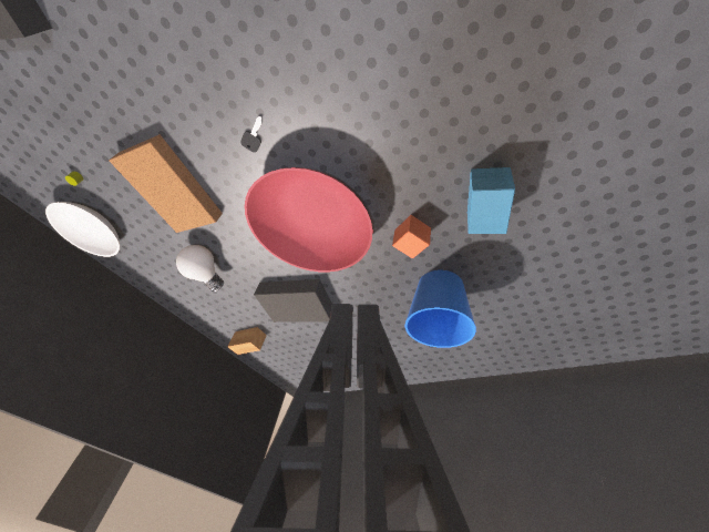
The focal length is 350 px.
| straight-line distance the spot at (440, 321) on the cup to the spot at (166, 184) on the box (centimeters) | 41.8 |
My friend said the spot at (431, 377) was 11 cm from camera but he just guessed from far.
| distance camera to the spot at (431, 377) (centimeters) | 72 |
